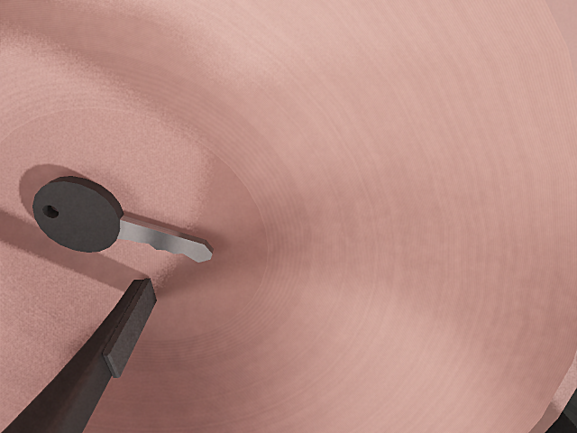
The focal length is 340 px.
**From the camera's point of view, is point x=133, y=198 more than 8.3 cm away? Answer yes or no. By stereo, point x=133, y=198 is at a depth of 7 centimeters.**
No

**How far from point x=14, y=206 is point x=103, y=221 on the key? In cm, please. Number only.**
1.9

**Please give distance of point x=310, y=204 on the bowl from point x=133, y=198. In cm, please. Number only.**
3.6

